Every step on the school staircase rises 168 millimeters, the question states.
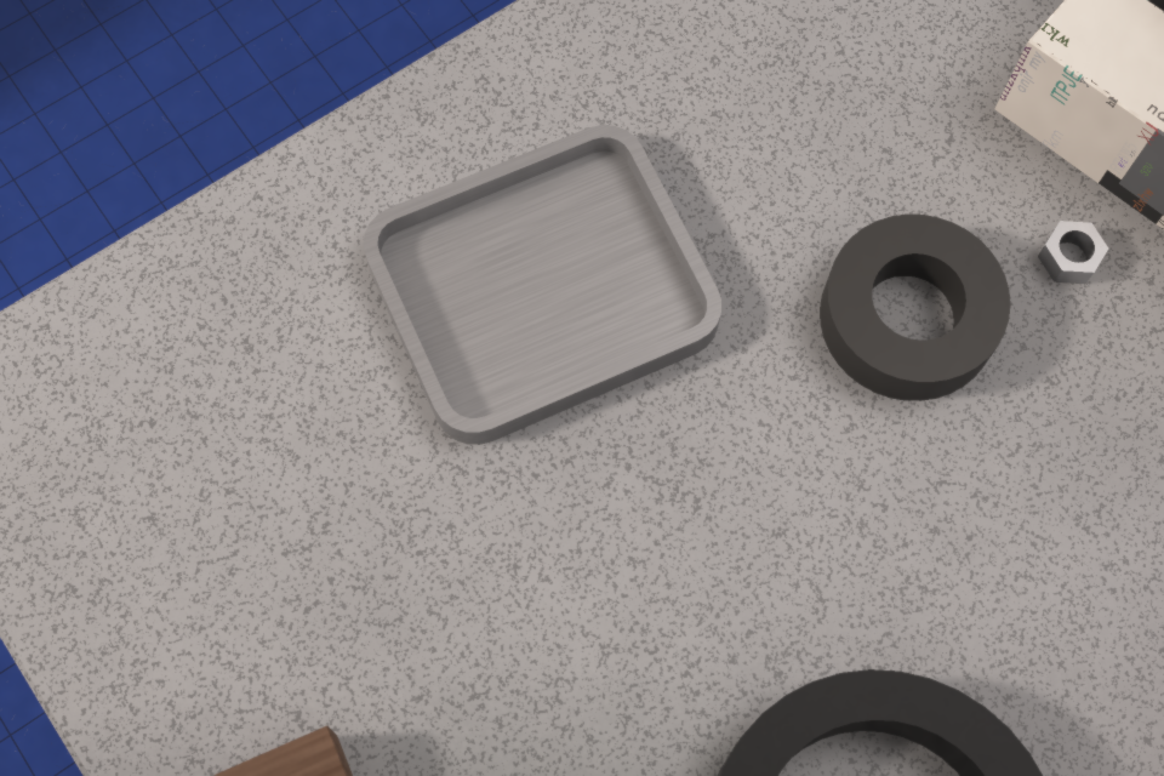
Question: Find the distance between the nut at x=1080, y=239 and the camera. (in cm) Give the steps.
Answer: Physical size ≈ 1.9 cm
Edges: (1049, 237), (1096, 267)
Size in the image = √((1096 − 1049)² + (267 − 237)²) = 56 px
Focal length ≈ 1620 px
Depth = focal length × physical size ÷ size in the image = 1620 × 1.9 ÷ 56 = 55.0 cm
